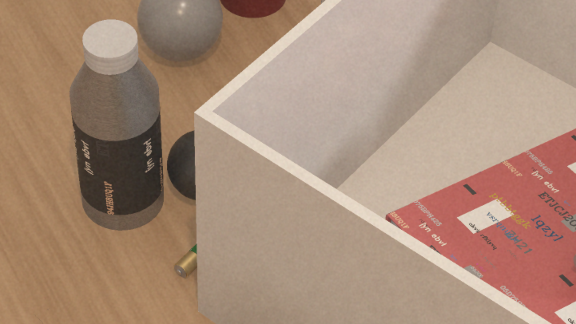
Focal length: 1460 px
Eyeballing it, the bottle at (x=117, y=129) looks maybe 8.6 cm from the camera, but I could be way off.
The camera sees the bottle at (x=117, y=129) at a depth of 81.2 cm.
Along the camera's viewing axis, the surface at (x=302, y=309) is 76.3 cm out.
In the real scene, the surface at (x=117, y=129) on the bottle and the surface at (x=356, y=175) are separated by 17.3 cm, point to point.
